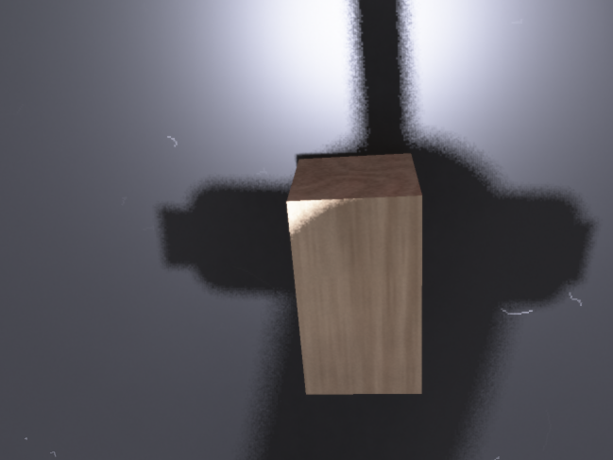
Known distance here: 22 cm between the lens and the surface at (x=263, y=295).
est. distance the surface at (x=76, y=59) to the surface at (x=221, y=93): 5 cm
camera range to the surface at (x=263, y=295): 22 cm
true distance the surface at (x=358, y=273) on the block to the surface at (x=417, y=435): 11 cm
